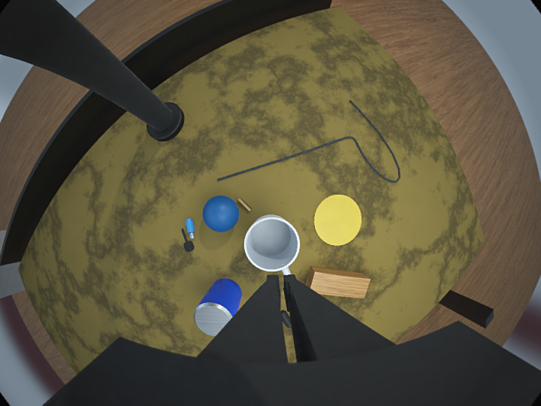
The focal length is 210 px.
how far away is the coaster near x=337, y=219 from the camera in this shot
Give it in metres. 0.397m
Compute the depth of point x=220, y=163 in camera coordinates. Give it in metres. 0.399m
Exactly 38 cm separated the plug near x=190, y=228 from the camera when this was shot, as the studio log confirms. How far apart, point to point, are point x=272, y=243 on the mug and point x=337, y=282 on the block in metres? 0.148m
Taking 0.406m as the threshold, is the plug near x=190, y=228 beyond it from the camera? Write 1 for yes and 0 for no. 0
